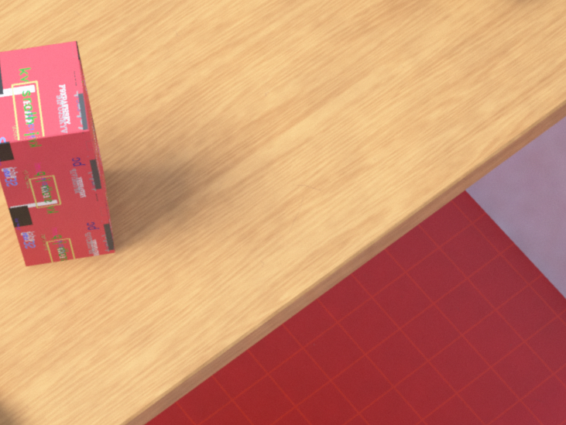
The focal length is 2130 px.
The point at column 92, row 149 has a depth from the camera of 1.52 m.
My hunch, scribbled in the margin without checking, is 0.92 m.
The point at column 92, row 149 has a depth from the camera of 1.52 m.
